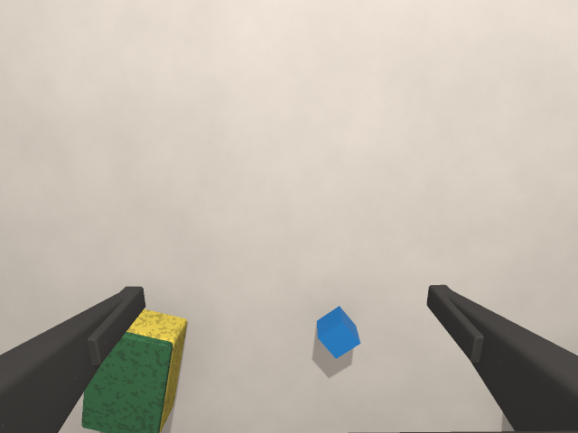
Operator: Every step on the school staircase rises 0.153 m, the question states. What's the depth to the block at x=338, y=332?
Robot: 0.237 m.
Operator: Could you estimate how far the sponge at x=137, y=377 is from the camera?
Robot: 0.238 m.
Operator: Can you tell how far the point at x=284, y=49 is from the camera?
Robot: 0.21 m.
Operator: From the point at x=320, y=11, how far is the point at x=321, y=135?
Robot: 0.076 m.
